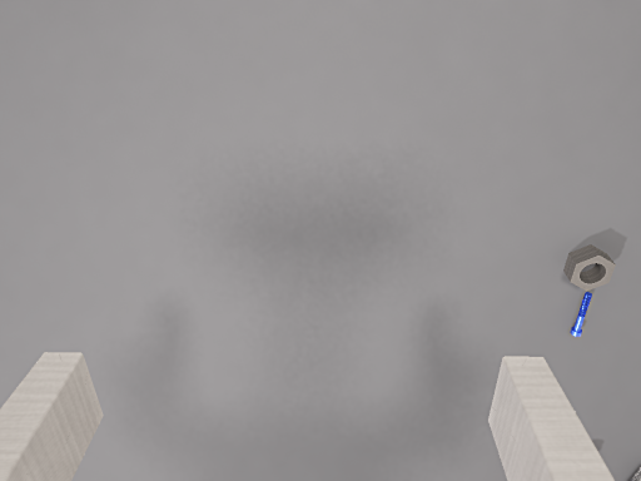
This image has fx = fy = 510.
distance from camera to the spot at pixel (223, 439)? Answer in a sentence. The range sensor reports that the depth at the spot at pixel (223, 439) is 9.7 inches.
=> You said it's 9.7 inches.
